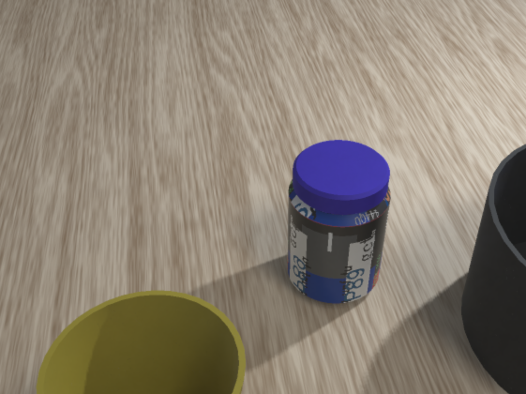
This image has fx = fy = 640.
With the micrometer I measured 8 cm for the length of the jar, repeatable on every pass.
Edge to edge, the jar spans 5 cm.
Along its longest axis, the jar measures 8 cm.
